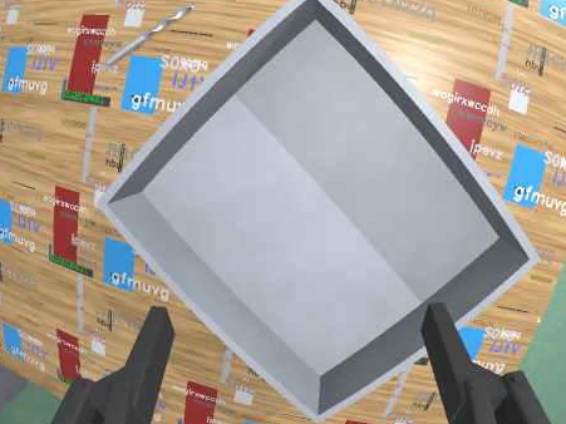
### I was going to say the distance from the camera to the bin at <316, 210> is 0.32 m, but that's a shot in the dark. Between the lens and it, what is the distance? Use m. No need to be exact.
0.27 m

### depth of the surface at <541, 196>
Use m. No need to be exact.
0.24 m

